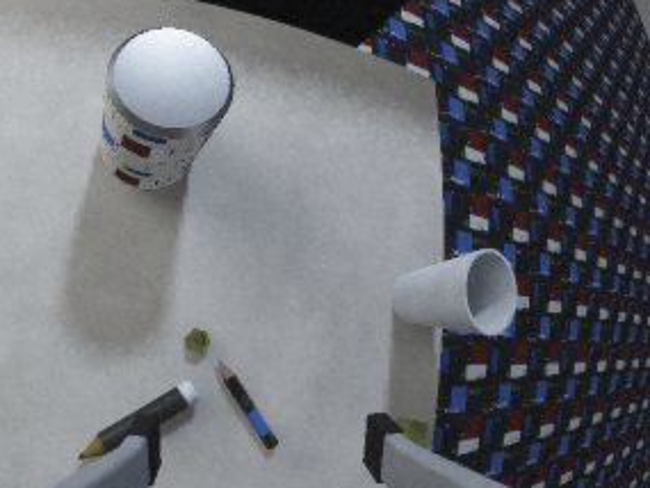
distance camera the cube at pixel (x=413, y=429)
~37.6 cm

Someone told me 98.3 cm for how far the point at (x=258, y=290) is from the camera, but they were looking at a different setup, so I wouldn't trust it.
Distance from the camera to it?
~34.7 cm

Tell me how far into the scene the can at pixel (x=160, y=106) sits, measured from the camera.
~22 cm

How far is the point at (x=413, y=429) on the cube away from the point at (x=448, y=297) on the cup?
~13.1 cm

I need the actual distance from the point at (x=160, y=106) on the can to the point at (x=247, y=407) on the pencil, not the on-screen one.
~22.2 cm

